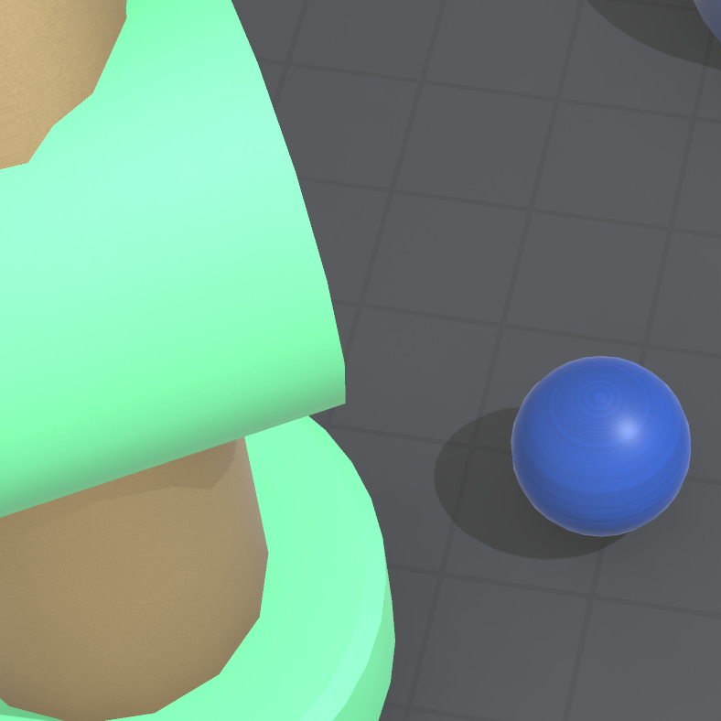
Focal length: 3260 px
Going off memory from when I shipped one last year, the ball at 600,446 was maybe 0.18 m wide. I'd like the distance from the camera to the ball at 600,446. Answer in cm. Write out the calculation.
True size ≈ 3.9 cm
Edge pixels: (521, 406), (681, 486)
Size in the image = √((681 − 521)² + (486 − 406)²) = 179 px
Depth = focal length × true size / size in the image = 3260 × 3.9 / 179 = 71.0 cm
